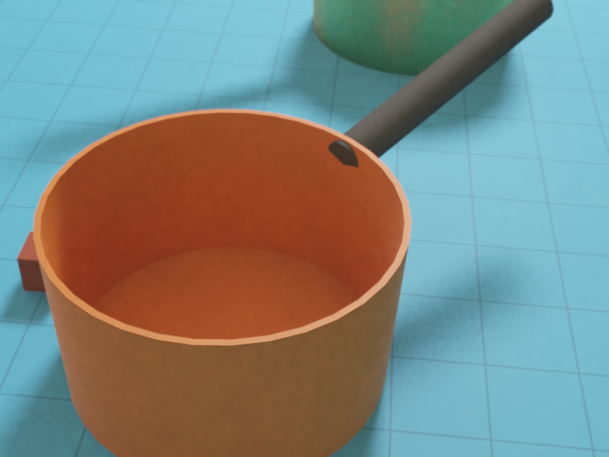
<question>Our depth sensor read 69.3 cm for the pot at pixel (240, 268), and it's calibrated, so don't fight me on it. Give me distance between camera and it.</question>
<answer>69.3 cm.</answer>
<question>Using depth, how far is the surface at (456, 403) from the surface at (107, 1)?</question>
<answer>Approx. 65.6 cm.</answer>
